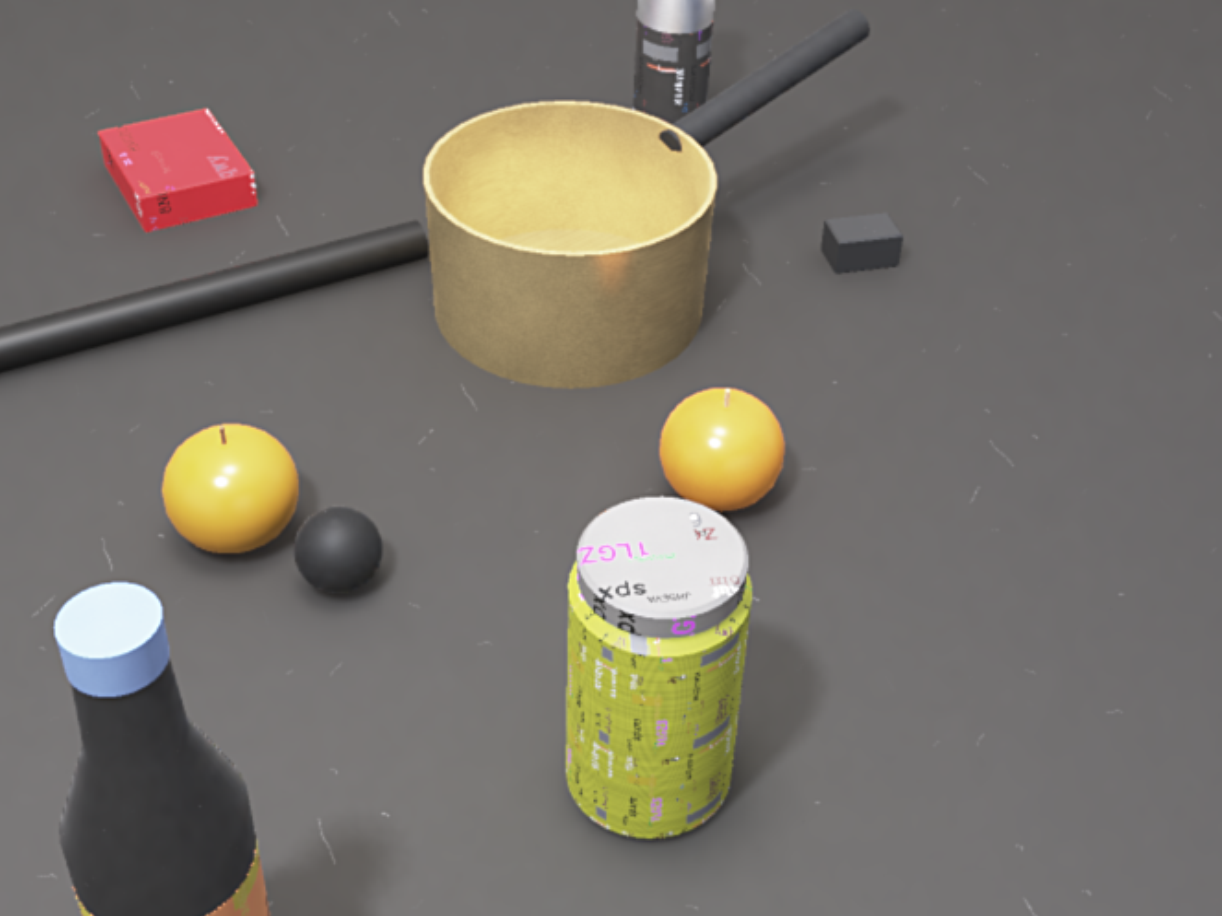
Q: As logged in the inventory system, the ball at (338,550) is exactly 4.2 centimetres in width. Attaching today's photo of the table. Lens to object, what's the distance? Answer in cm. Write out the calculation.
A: Real size ≈ 4.2 cm (your figure)
Edge pixels: (293, 550), (382, 550)
Size in the image = 382 - 293 = 89 px
Focal length ≈ 1630 px
Depth = focal length * real size / size in the image = 1630 * 4.2 / 89 = 76.9 cm
